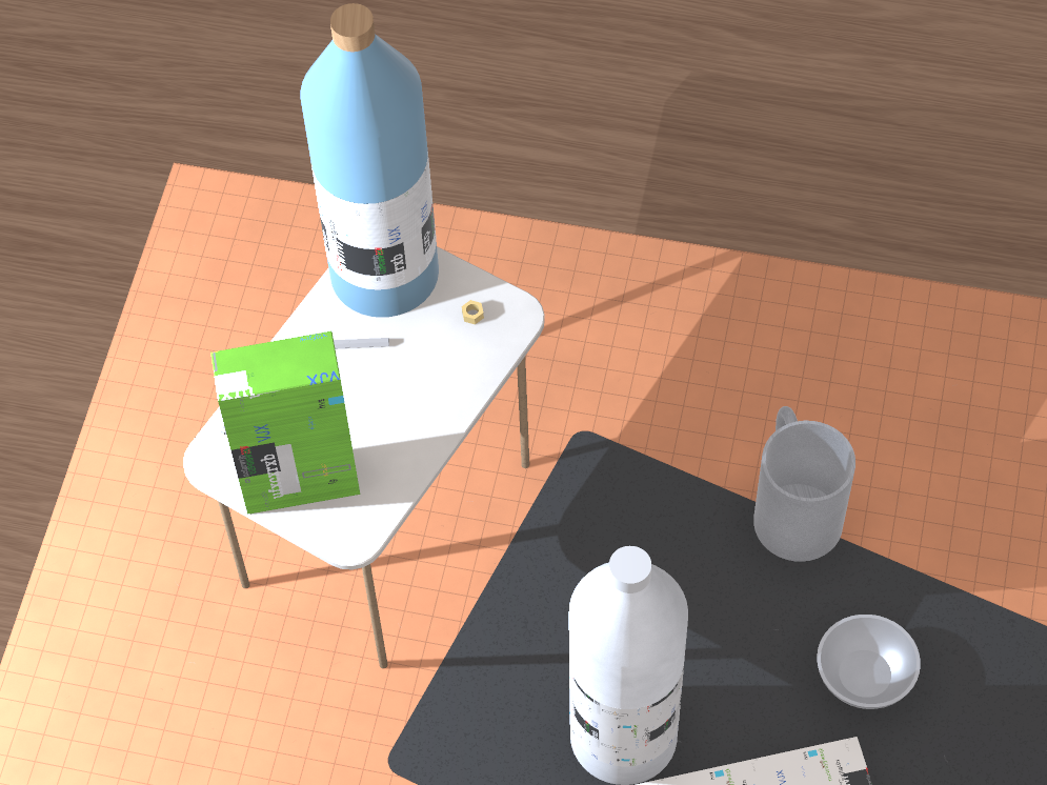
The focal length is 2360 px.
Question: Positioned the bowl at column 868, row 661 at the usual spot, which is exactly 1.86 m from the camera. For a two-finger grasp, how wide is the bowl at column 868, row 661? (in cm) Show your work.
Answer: Distance from the camera ≈ 186.0 cm (your figure)
Edges: (832, 625), (903, 696)
Size in the image = √((903 - 832)² + (696 - 625)²) = 100 px
Real size = distance from the camera · size in the image / focal length = 186.0 · 100 / 2360 = 7.9 cm
